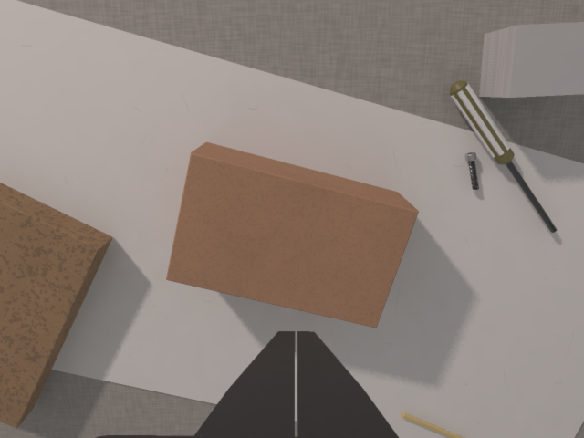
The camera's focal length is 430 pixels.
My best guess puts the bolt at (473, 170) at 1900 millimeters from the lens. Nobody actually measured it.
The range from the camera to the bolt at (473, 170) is 315 millimeters.
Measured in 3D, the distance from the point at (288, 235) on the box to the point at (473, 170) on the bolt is 149 millimeters.
